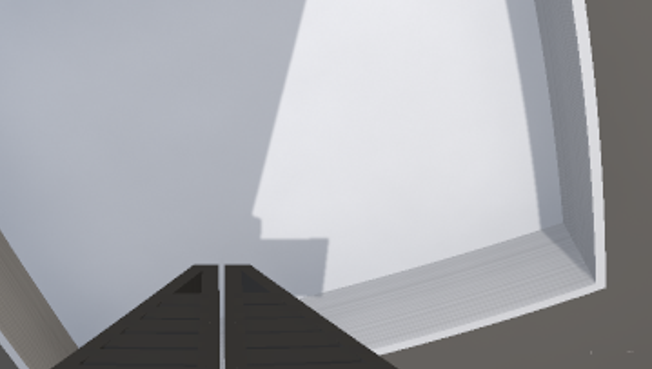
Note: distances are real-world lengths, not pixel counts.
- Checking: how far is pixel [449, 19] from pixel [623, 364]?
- 19.5 cm
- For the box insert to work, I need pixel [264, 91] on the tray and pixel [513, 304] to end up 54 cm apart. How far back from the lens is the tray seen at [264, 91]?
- 21.1 cm
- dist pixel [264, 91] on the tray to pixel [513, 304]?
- 10.5 cm
